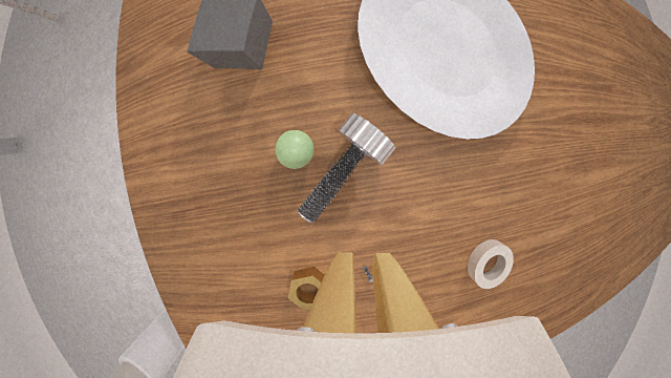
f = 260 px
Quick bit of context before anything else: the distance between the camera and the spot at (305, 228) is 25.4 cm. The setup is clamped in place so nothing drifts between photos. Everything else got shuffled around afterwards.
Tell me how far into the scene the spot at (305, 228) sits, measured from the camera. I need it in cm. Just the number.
25.4
